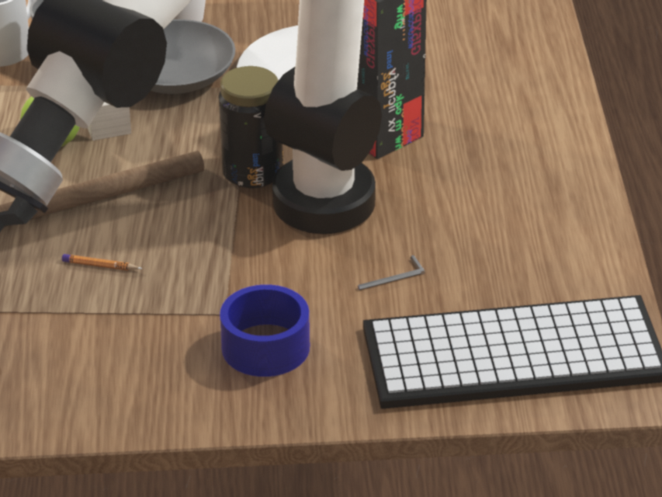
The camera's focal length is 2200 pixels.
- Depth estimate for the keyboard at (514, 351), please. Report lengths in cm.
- The keyboard at (514, 351) sits about 227 centimetres away.
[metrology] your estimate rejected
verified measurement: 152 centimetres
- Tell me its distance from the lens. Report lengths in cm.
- Depth: 152 centimetres.
